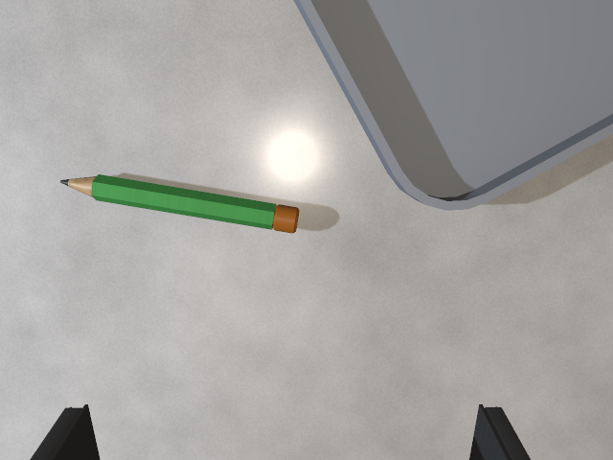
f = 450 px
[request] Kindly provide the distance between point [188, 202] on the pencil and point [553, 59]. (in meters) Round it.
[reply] ~0.15 m
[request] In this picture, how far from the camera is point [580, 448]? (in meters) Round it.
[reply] ~0.2 m
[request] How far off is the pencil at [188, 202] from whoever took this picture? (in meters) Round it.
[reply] ~0.17 m
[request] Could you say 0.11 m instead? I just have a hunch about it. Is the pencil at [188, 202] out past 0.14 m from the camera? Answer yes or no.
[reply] yes
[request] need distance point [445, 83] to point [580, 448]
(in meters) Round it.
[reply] ~0.17 m
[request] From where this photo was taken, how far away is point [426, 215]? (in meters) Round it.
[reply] ~0.18 m
